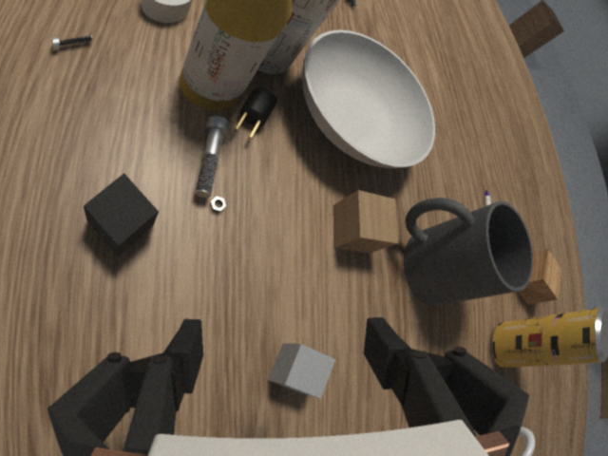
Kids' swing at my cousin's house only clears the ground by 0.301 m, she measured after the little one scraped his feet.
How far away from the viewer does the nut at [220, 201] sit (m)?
roughly 0.271 m

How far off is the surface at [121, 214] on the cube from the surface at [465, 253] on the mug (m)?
roughly 0.247 m

